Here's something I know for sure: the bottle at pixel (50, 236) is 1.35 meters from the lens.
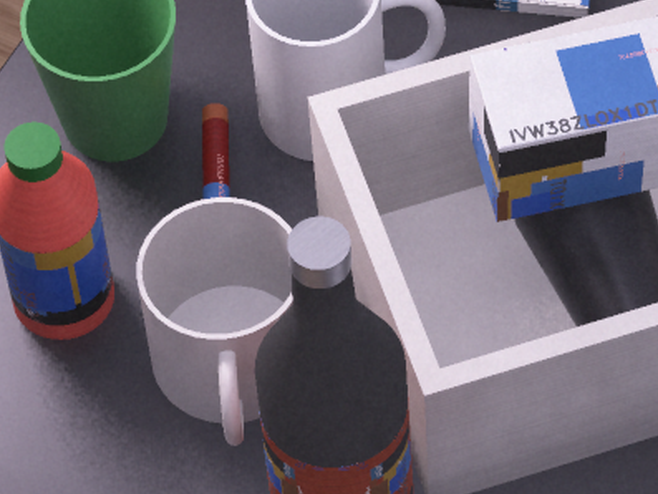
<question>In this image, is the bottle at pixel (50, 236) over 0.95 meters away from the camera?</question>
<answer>Yes</answer>
